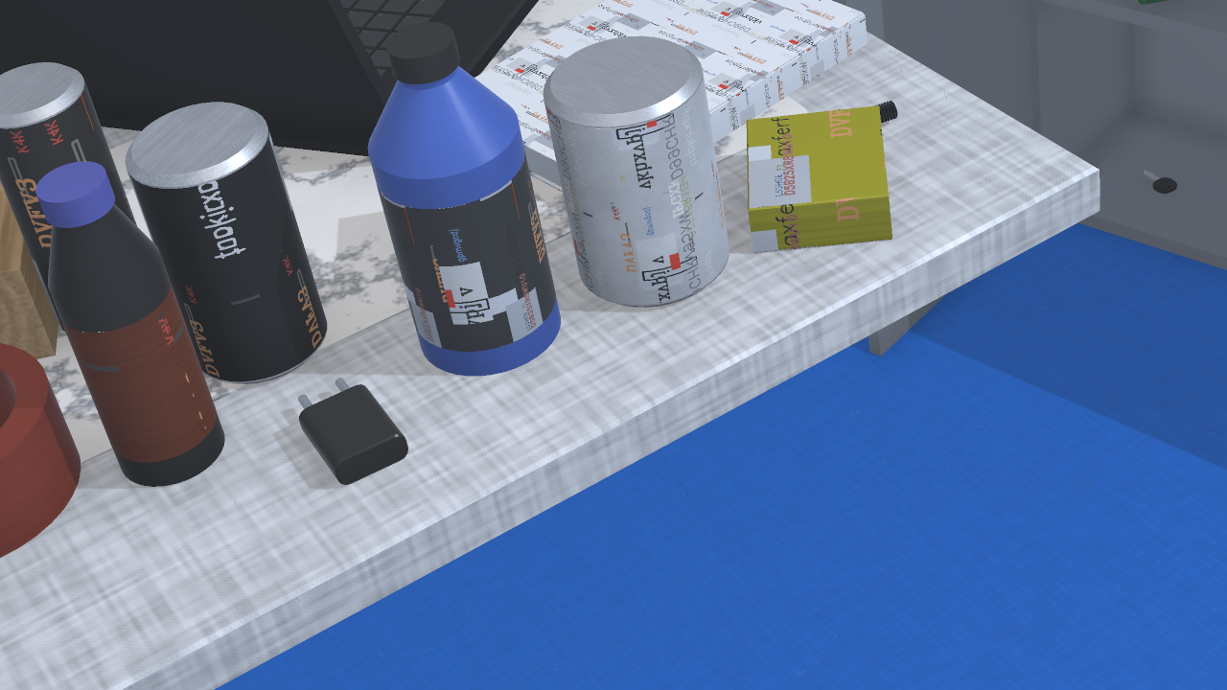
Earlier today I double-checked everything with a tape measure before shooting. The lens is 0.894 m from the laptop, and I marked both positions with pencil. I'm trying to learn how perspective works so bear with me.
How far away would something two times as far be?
It works out to 1.788 m.
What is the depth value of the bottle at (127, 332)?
That's 0.734 m.
